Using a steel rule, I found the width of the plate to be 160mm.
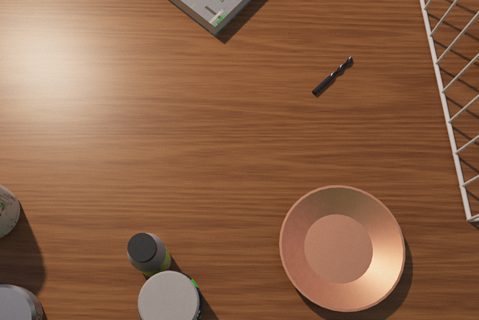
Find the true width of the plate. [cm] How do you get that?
True size = 16.0 cm, as given
Answer: 16.0 cm
